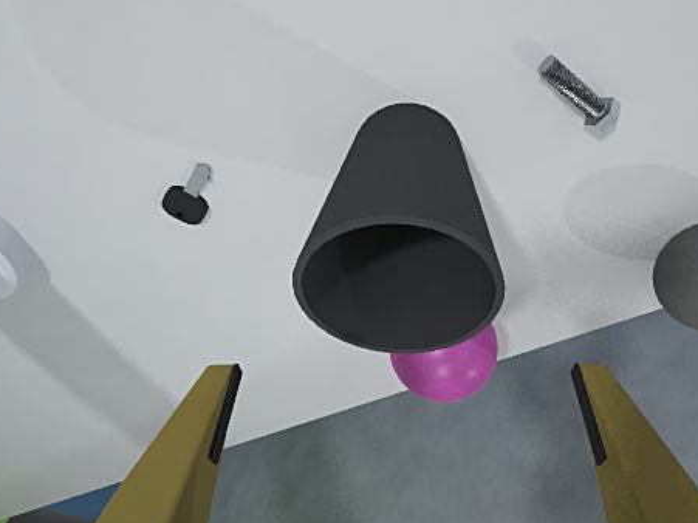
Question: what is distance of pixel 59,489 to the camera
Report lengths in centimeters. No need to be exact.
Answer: 74cm.

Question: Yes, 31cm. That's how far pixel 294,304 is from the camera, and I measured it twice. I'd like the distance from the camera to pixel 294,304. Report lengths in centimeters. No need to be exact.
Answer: 31cm.

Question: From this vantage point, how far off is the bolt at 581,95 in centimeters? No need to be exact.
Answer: 17cm.

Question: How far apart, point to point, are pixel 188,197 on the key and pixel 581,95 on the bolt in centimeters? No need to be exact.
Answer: 20cm.

